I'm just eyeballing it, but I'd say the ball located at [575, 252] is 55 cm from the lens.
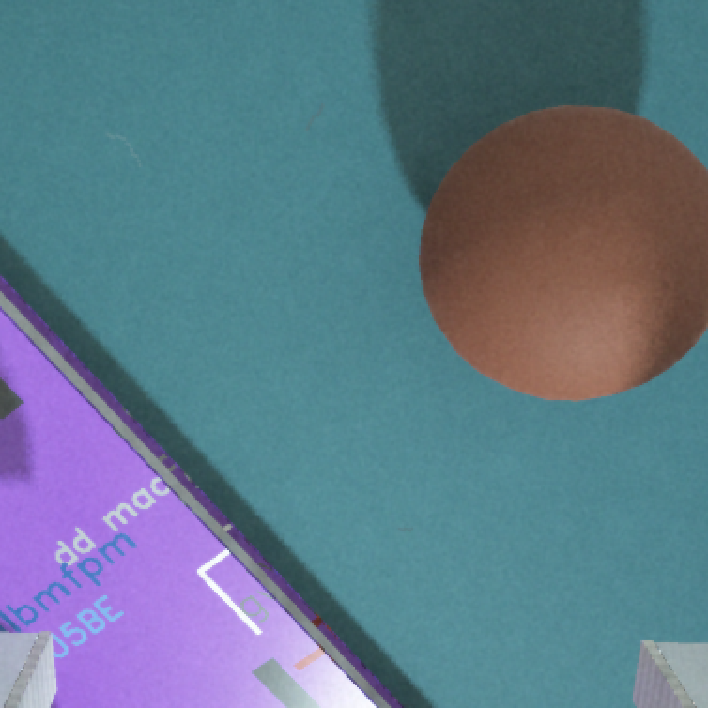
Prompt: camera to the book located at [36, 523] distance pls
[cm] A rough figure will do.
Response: 13

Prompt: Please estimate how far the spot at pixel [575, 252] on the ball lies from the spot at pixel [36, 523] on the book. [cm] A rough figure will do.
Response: 10

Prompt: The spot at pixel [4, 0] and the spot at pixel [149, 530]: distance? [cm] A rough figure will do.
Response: 9

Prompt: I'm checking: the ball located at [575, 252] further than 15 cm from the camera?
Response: No

